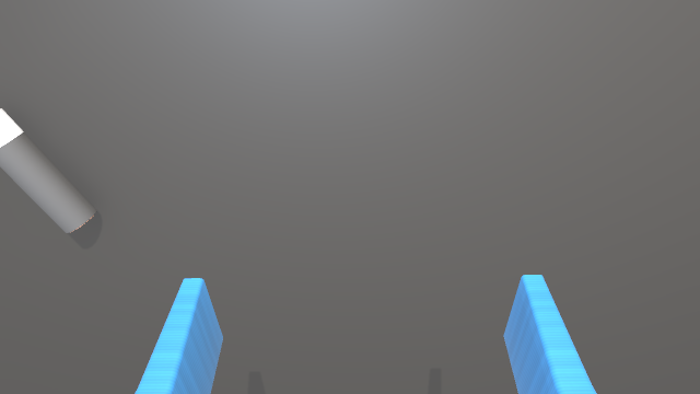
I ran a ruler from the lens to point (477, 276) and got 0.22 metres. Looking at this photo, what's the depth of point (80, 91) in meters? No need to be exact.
0.19 metres
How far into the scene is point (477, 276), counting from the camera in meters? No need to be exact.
0.22 metres
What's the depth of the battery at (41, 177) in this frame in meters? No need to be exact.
0.19 metres
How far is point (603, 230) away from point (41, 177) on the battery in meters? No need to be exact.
0.22 metres
